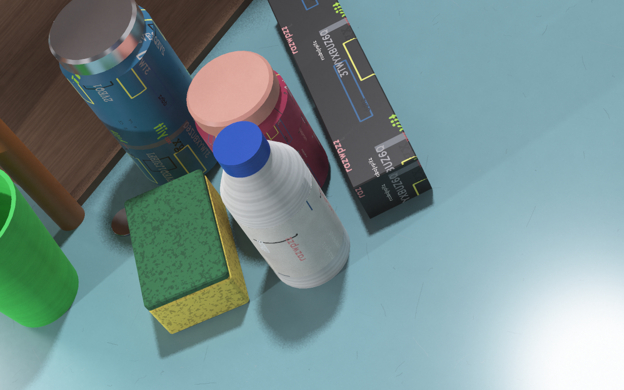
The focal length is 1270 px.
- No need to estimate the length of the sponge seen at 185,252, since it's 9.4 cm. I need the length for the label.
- 9.4 cm
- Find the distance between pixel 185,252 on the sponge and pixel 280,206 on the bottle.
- 9.5 cm
